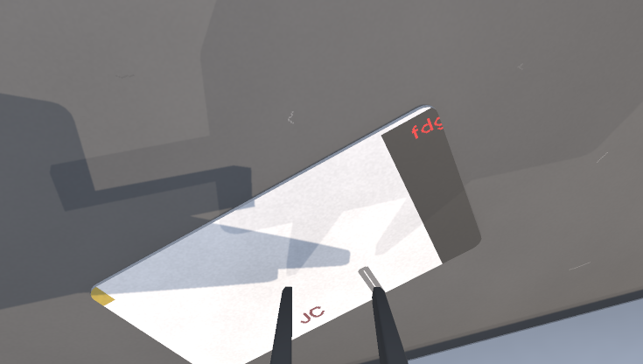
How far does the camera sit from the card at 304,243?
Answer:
12cm
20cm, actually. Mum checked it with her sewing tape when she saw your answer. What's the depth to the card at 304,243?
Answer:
20cm
